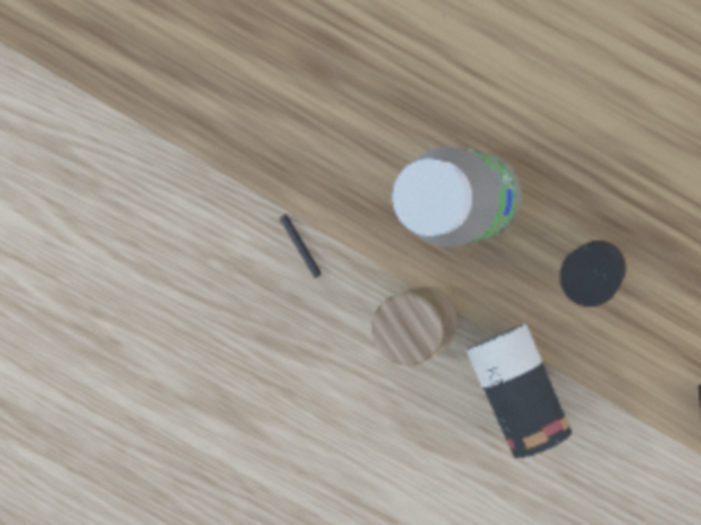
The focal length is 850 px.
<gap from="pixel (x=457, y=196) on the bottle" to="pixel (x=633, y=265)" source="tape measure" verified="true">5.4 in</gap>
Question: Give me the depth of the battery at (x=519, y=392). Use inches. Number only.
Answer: 17.8

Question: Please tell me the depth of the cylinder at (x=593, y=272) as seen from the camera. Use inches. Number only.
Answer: 16.6

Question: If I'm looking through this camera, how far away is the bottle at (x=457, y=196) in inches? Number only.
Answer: 15.1

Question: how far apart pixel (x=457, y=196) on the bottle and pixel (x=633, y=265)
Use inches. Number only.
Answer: 5.4

